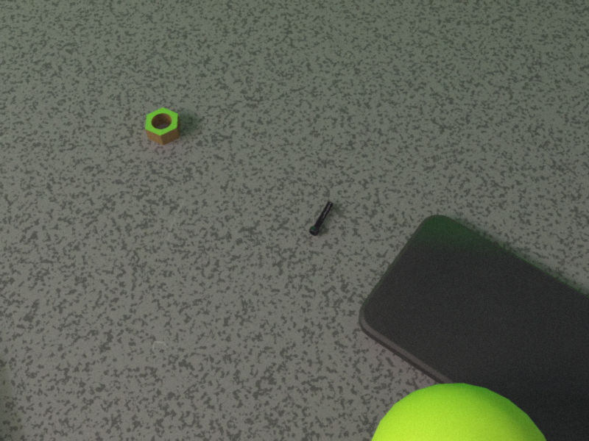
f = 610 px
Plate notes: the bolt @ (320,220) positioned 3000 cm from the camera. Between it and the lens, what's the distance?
It looks closer to 28.7 cm, so I'd double-check that 3000 cm.

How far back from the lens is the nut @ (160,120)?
32 cm

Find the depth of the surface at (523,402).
23.9 cm

